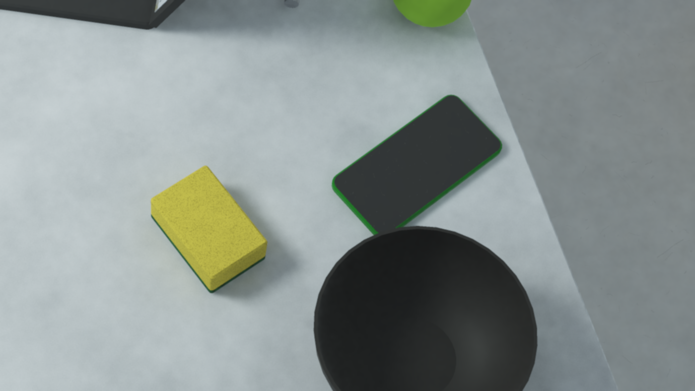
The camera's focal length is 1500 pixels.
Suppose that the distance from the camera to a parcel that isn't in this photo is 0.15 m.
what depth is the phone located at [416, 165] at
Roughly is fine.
1.4 m
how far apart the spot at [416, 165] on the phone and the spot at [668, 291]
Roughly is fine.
1 m
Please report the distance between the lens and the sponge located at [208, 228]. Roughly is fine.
1.3 m
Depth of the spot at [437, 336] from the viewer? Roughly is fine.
1.3 m
